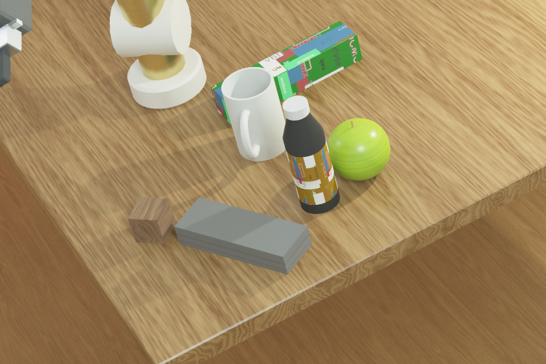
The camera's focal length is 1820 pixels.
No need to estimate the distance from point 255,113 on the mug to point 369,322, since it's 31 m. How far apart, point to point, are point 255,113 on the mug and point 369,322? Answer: That 31 m doesn't fit this picture. I'd estimate 0.99 m.
